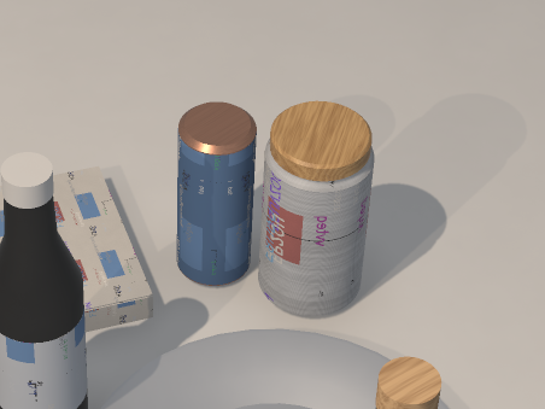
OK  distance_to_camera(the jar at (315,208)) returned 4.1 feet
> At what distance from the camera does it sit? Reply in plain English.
It's 4.1 feet away.
